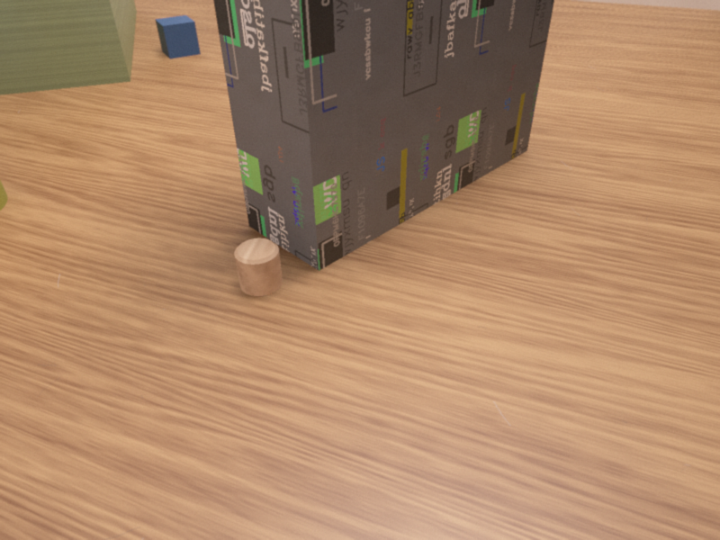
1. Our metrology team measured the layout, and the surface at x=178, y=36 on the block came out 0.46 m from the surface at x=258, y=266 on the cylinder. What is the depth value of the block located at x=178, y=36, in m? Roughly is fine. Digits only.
0.63
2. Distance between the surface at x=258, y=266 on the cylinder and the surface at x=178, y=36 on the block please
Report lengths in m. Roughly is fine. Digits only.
0.46
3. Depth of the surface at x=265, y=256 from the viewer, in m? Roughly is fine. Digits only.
0.28
